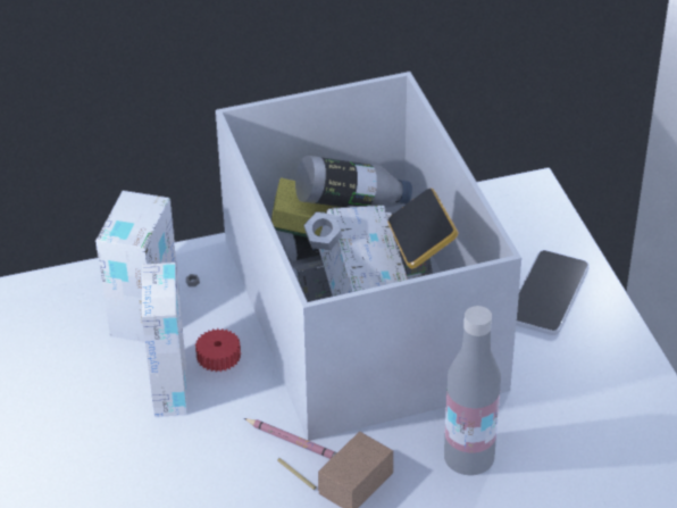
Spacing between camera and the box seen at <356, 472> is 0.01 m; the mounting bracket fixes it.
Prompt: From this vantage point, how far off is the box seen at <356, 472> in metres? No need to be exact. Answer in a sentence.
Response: I think there's been a mix-up: it looks like 1.9 m, not 0.01 m.

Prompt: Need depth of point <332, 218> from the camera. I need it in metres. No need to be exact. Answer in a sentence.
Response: It's 2 m away.

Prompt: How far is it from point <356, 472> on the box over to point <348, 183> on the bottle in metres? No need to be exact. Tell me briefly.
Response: 0.4 m

